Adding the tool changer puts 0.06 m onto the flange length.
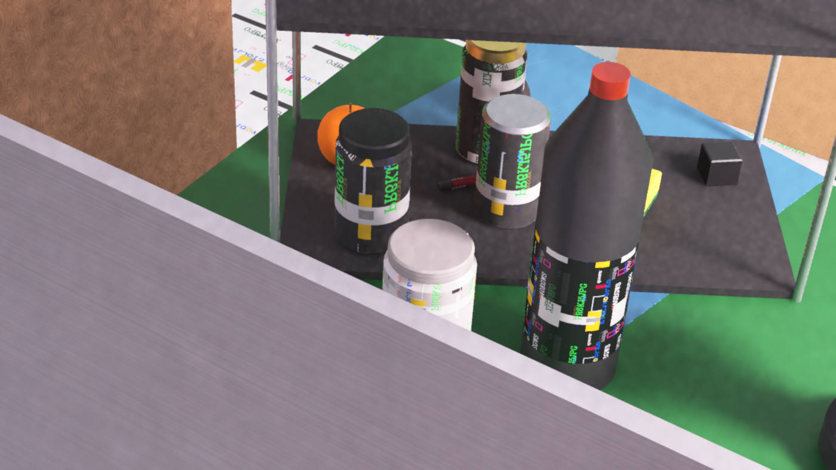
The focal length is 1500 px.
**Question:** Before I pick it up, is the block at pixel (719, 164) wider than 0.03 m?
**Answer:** yes

